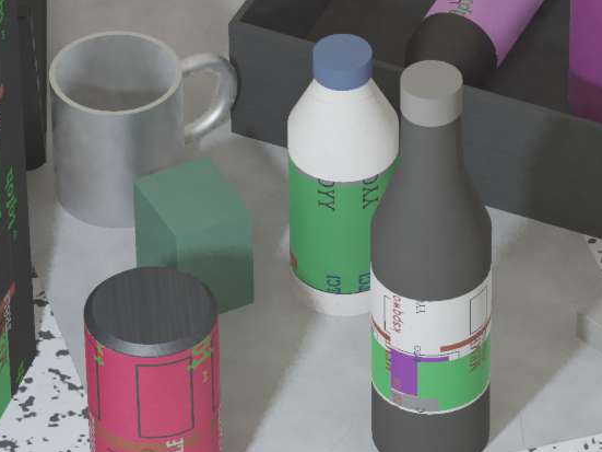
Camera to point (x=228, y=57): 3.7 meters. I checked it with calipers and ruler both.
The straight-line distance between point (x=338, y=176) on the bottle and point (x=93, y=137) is 0.17 meters.
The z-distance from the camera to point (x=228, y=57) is 3.7 meters.
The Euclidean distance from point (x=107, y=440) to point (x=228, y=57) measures 0.42 meters.
